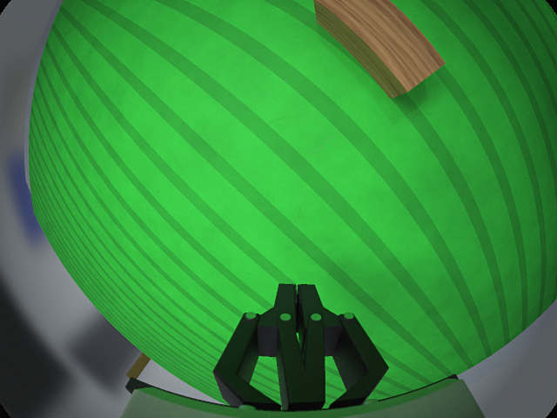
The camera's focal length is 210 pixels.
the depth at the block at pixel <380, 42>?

8.1 cm

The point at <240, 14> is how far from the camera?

11.7 cm

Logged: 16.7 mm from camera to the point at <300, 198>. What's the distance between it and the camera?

It looks closer to 16.7 cm, so I'd double-check that 16.7 mm.

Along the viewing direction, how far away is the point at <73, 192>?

25.5 cm

